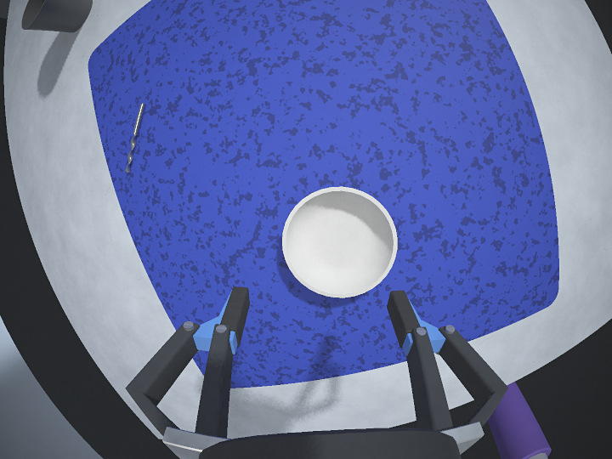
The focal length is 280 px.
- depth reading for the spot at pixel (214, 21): 19 cm
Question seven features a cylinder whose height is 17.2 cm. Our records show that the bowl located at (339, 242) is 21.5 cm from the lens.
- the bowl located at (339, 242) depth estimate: 21.5 cm
